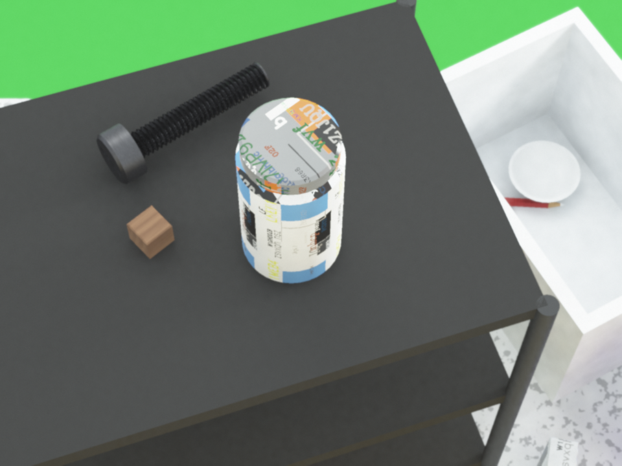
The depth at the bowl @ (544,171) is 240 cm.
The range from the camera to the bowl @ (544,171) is 240 cm.
